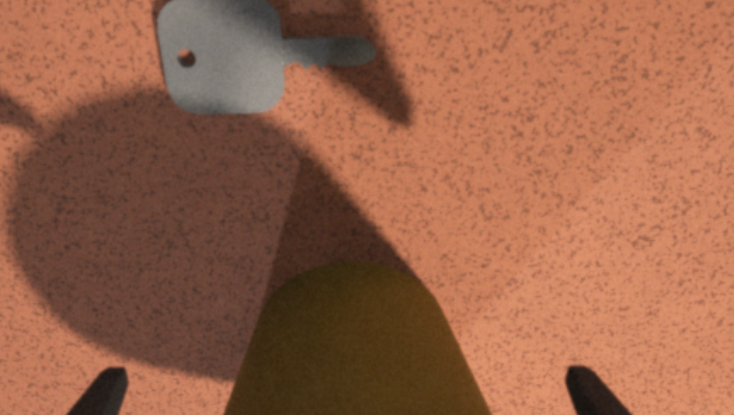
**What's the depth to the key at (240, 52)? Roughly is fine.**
13 cm.

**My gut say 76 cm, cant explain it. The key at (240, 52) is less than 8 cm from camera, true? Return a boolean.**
False

